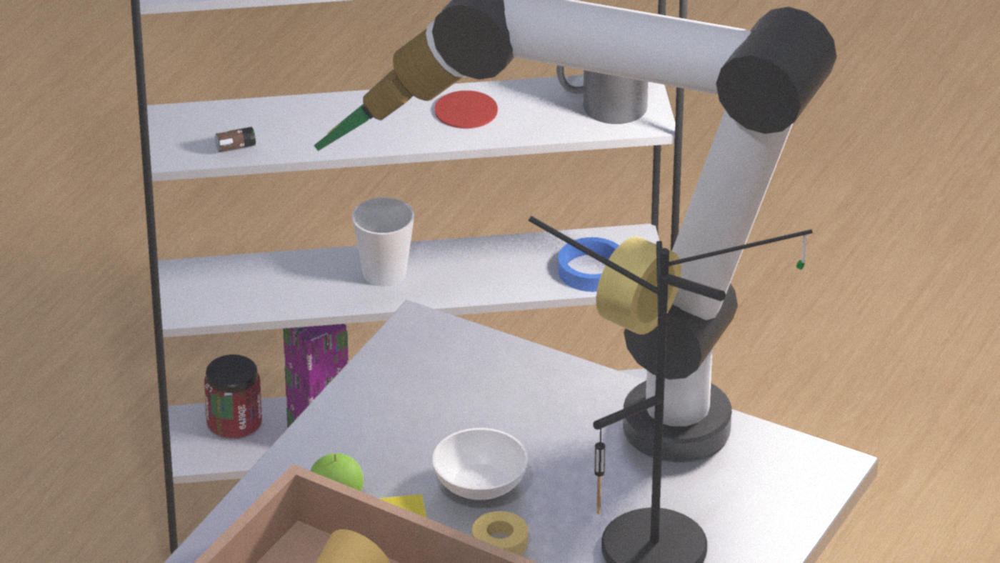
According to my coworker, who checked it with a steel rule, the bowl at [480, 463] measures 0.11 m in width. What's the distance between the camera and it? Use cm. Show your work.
Real size ≈ 11.0 cm, as given
Endpoints: (433, 464), (526, 464)
Size in pixels = 526 − 433 = 93 px
Focal length ≈ 3660 px
Distance = focal length × real size ÷ size in pixels = 3660 × 11.0 ÷ 93 = 432.9 cm
